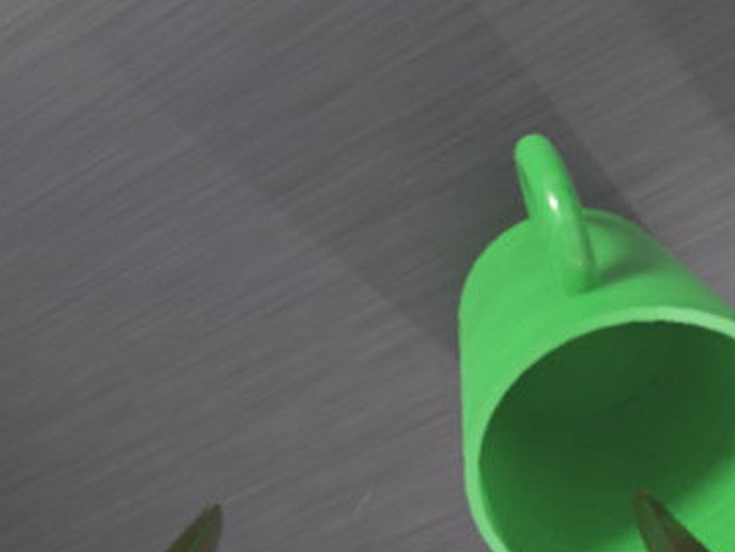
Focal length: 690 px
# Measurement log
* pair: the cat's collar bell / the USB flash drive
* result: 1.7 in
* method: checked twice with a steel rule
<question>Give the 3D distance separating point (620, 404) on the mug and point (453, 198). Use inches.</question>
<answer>roughly 4.1 in</answer>
